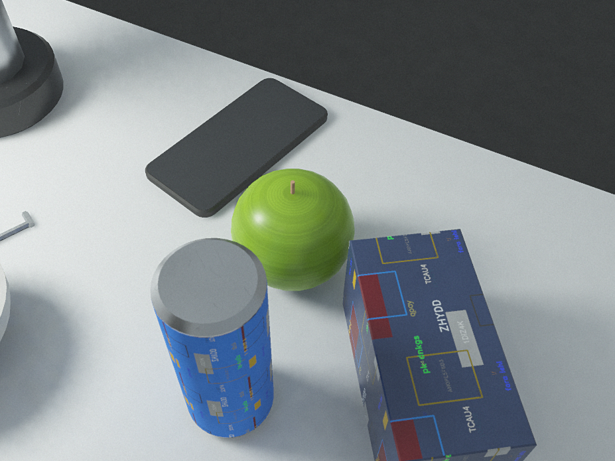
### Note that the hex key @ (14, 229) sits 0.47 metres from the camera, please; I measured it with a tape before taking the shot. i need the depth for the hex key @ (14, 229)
0.47 metres

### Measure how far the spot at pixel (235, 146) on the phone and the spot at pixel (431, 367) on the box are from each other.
0.257 metres

